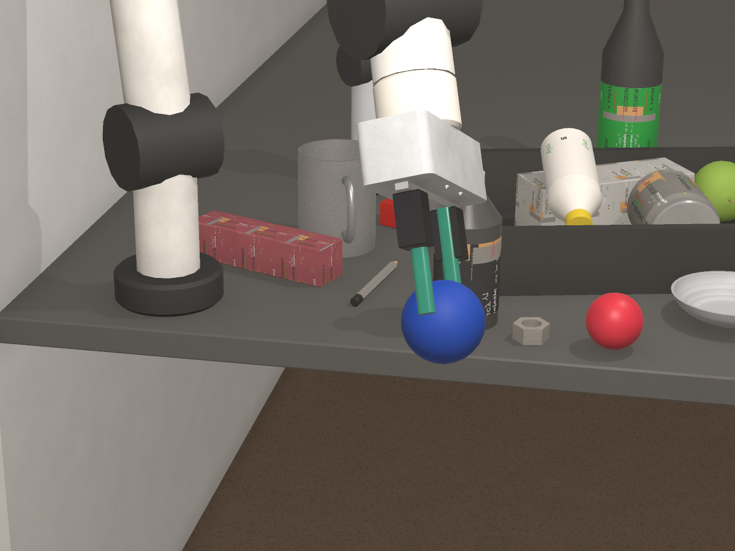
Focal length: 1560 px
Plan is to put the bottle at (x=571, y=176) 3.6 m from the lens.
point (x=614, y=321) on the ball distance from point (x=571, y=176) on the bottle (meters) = 0.3
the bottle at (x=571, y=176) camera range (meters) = 1.7
